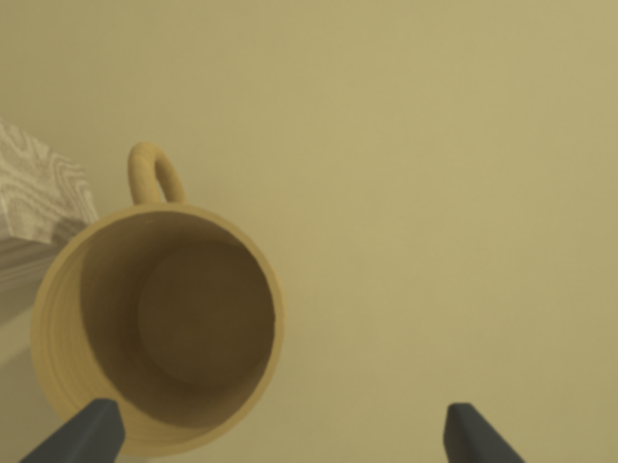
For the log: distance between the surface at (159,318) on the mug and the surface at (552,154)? About 24.7 cm.
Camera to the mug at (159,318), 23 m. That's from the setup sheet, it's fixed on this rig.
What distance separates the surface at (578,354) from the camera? About 24.1 cm.
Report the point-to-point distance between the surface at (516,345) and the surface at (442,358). About 4.4 cm.
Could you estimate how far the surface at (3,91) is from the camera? About 24.8 cm.
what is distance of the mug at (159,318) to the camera Roughly 23 cm. The 23 m figure must have the wrong number or unit.
